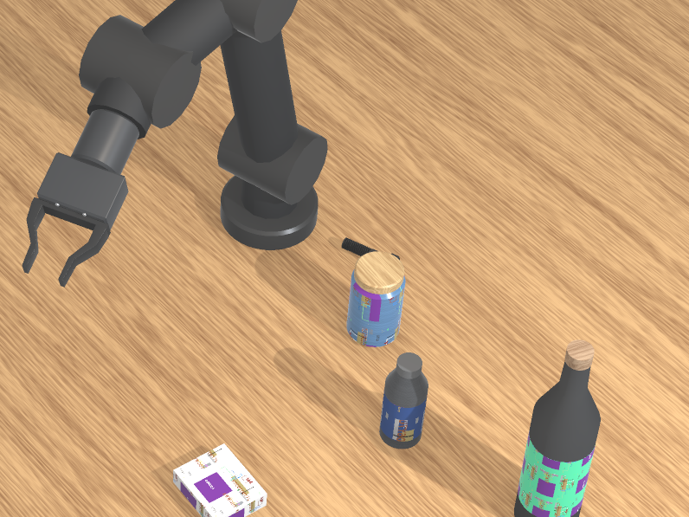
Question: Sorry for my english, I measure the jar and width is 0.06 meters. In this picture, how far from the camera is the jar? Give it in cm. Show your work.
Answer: Actual size ≈ 6.0 cm (given)
Endpoints: (350, 296), (402, 301)
Size in pixels = sqrt((402 - 350)^2 + (301 - 296)^2) = 52 px
Focal length ≈ 2420 px
Depth = focal length * actual size / size in pixels = 2420 * 6.0 / 52 = 279.2 cm
